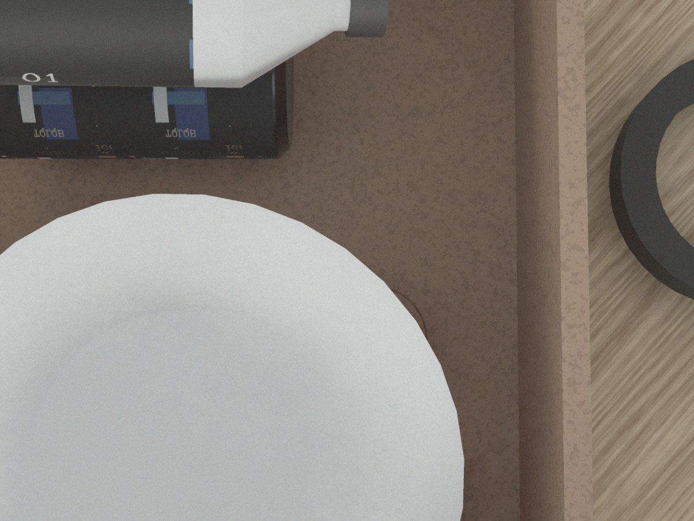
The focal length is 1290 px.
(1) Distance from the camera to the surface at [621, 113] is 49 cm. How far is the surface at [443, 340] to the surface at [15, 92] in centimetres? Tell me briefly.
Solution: Straight line: 17.6 cm.
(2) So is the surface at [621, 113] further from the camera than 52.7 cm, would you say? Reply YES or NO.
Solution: NO
